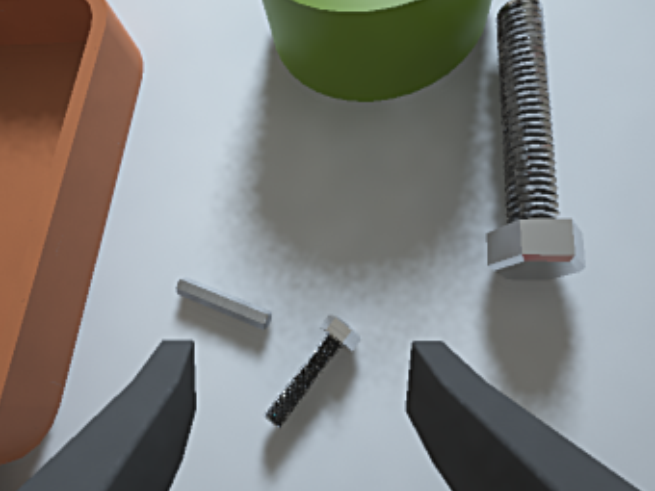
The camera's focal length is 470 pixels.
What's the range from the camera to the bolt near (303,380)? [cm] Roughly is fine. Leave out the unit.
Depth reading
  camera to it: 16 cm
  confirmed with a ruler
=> 16
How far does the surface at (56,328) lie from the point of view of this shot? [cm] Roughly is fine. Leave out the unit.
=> 17
